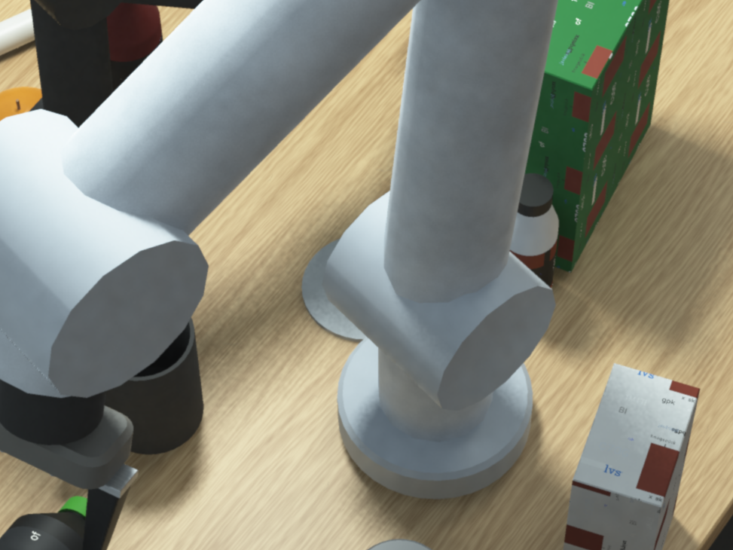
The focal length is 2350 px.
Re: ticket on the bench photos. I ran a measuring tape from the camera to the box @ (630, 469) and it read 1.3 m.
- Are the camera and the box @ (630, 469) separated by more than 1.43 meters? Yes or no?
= No
